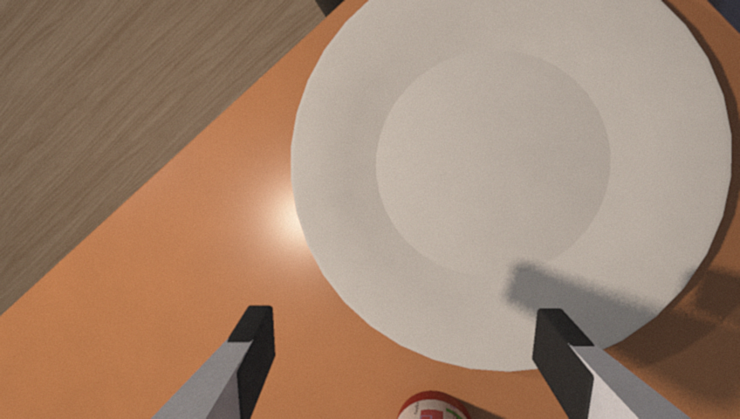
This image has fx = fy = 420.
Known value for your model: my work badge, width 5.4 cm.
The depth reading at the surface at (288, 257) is 31.6 cm.
